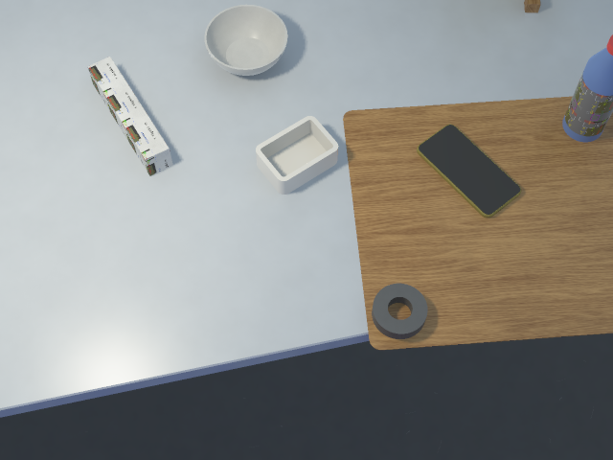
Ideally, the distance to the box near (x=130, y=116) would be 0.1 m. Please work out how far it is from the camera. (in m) 1.31 m
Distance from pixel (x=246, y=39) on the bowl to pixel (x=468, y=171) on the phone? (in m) 0.4 m
